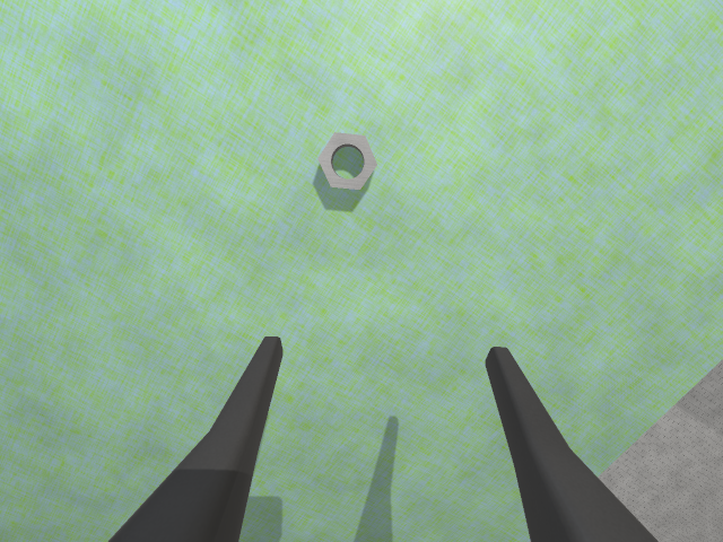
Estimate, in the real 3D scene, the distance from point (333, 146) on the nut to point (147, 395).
245 millimeters

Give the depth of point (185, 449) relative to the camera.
277 millimeters

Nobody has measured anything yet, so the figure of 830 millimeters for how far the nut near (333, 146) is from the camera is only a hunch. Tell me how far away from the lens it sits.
197 millimeters

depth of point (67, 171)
213 millimeters

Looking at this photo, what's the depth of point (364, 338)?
251 millimeters

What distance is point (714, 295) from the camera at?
248 millimeters

